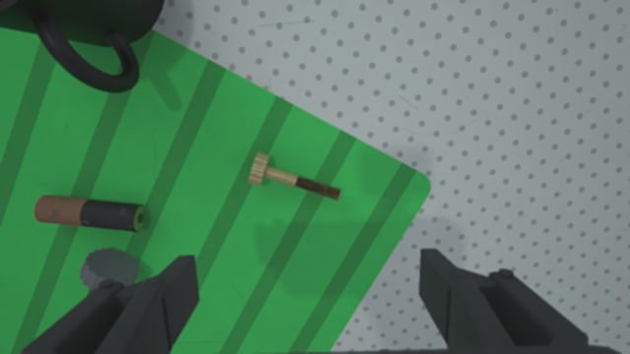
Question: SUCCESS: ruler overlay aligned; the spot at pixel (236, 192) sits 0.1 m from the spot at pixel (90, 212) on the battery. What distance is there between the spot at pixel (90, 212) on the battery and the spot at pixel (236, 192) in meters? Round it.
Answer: 0.1 m

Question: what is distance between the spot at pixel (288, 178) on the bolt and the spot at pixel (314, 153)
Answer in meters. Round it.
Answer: Around 0.03 m

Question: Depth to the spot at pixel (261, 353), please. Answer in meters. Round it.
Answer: Around 0.3 m

